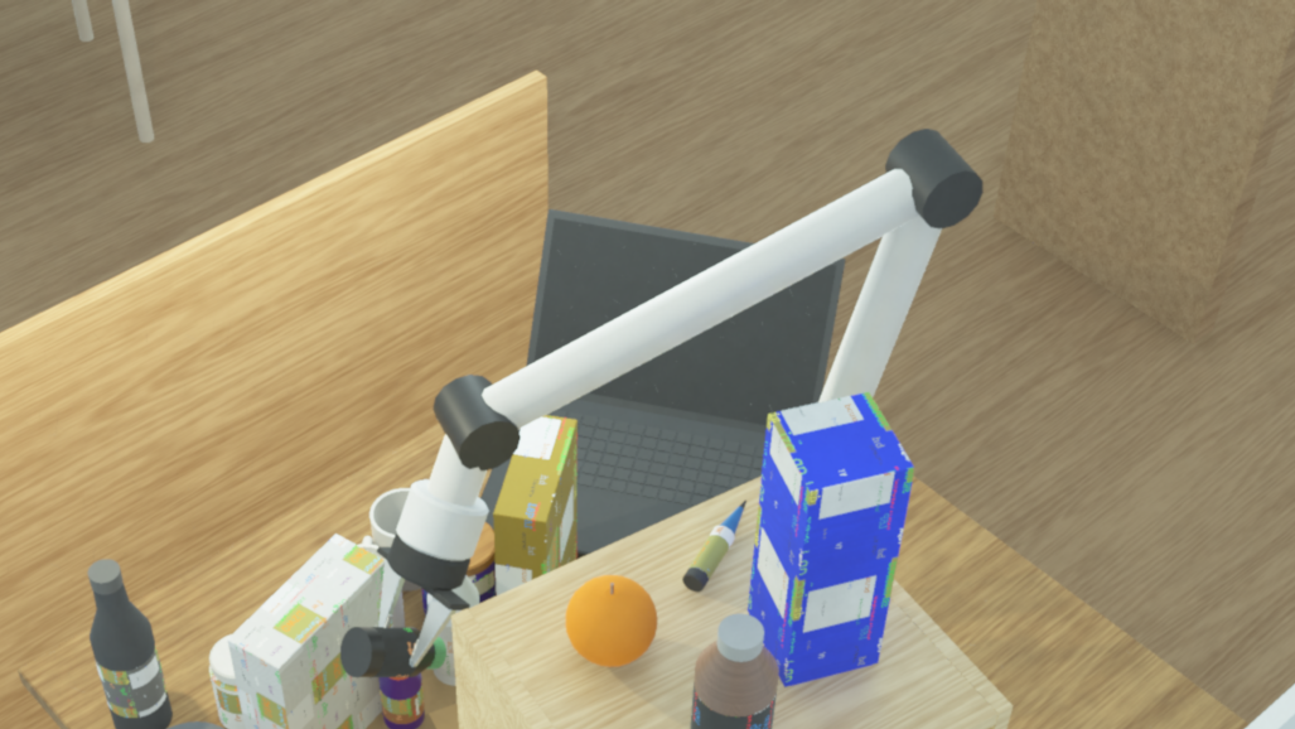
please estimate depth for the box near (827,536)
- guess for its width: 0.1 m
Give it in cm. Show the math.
True span ≈ 10.5 cm
Edge pixels: (755, 532), (899, 547)
Span in pixels = sqrt((899 - 755)^2 + (547 - 532)^2) = 145 px
Focal length ≈ 1940 px
Distance = focal length * true span / span in pixels = 1940 * 10.5 / 145 = 140.5 cm
